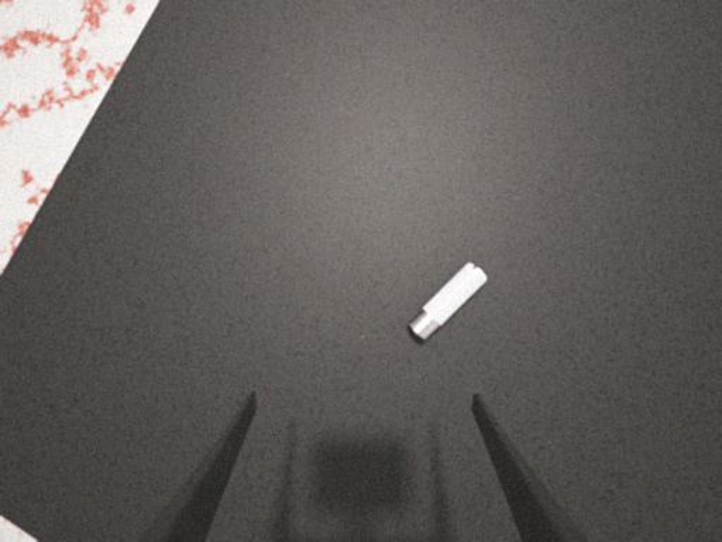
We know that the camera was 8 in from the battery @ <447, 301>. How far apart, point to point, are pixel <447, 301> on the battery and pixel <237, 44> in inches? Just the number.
9.5
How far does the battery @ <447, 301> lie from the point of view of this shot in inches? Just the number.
8
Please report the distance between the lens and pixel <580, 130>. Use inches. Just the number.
8.7
